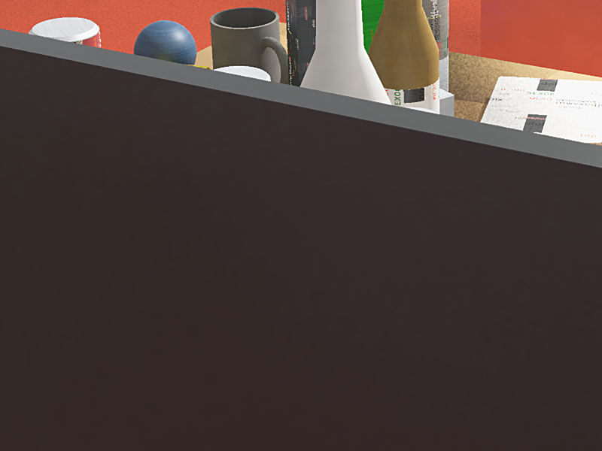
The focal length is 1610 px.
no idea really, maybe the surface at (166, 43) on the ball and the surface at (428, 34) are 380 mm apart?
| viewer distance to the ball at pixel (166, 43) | 1669 mm |
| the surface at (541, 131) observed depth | 1498 mm |
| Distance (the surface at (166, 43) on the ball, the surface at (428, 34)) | 410 mm |
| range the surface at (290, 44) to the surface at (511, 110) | 233 mm |
